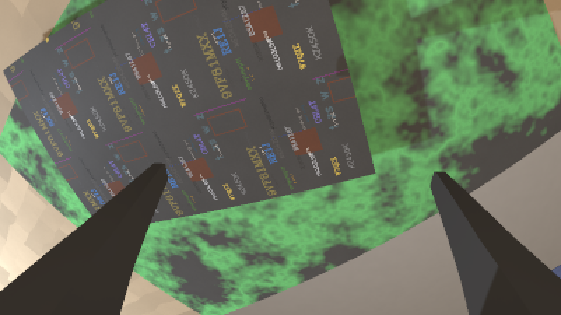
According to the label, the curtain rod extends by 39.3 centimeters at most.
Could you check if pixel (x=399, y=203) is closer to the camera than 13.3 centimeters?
no
